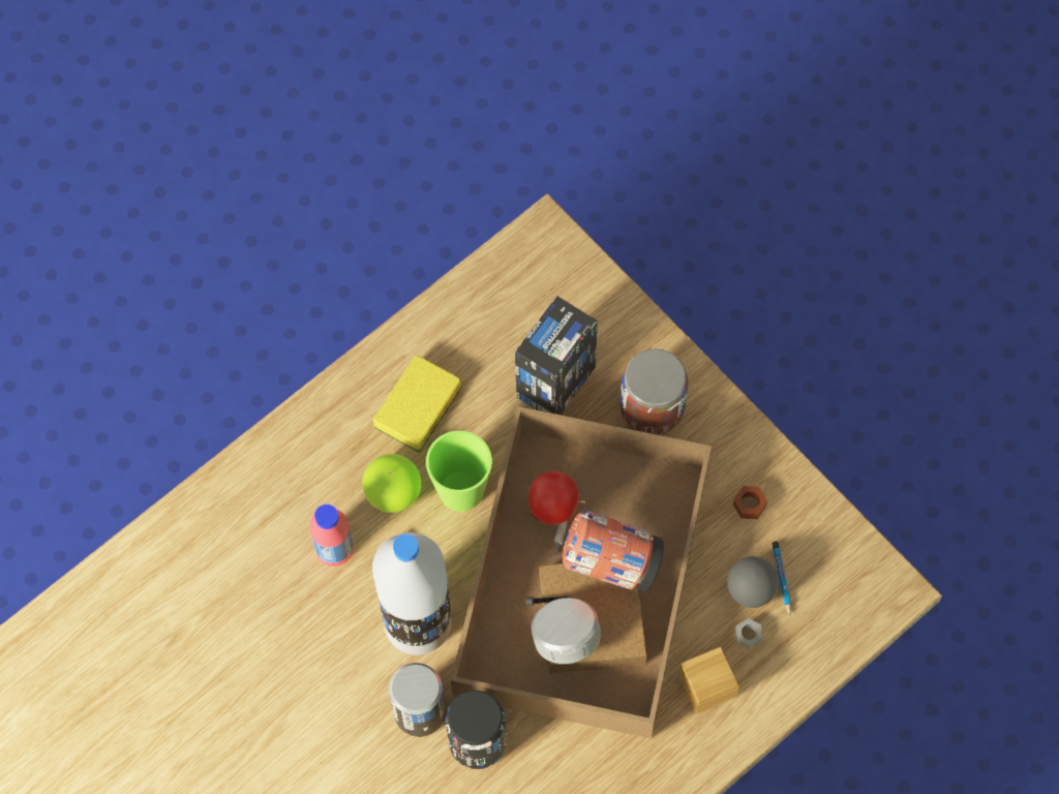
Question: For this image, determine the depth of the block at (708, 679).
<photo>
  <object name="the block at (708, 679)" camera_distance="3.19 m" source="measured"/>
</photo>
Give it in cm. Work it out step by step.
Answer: Depth = 319.0 cm (from the question)
No estimate is needed, so the answer is 319.0 cm.
